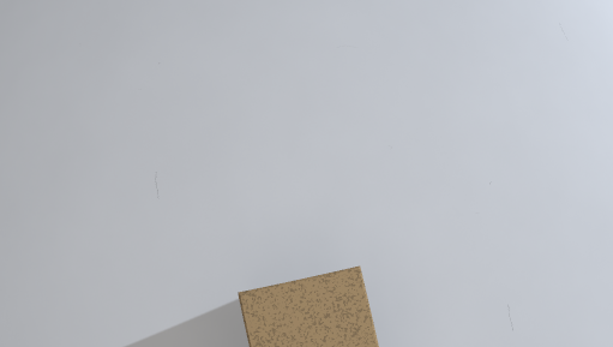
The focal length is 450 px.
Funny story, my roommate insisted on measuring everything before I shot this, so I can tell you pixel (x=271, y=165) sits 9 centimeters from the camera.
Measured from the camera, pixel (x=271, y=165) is 9 centimeters away.
